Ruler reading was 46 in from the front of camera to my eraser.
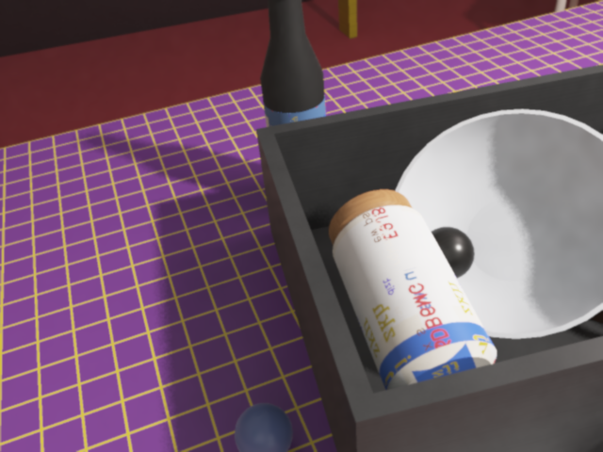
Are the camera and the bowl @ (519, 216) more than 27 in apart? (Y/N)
N
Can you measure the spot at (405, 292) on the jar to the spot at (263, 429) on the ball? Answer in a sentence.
From the spot at (405, 292) on the jar to the spot at (263, 429) on the ball it is 5 in.
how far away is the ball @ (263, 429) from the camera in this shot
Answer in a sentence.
In camera coordinates, the ball @ (263, 429) has a depth of 15 in.
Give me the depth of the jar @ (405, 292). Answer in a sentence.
Relative to the camera, the jar @ (405, 292) sits at a depth of 13 in.
